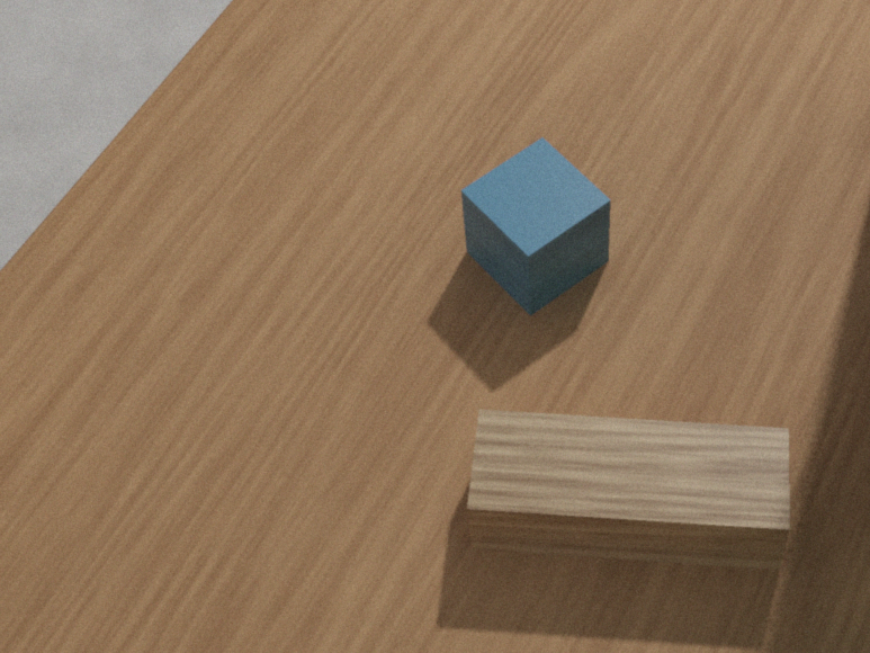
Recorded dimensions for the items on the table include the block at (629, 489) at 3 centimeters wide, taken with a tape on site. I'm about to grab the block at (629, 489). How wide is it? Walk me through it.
True size = 3.0 cm (as stated)
Answer: 3.0 cm
